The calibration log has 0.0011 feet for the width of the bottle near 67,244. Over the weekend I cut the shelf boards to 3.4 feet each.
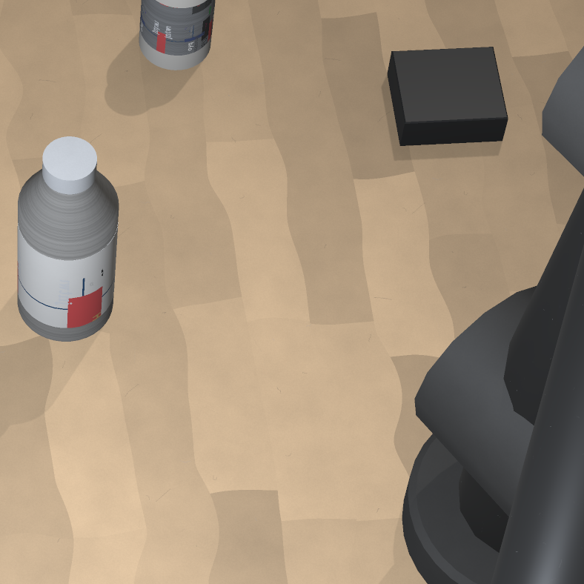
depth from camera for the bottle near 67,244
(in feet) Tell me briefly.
About 4.8 feet.
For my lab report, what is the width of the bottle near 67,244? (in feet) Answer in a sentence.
About 0.2 feet, going by the photo. Is 0.0011 feet a typo?
